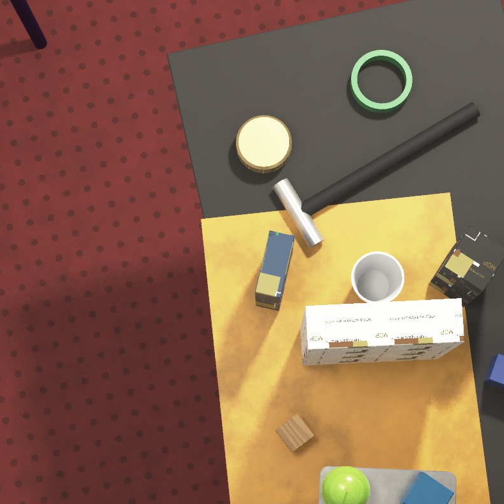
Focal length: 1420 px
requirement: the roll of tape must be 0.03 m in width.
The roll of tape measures 0.09 m across.
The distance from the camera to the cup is 2.16 m.
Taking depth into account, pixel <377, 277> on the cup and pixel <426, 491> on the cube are 0.39 m apart.
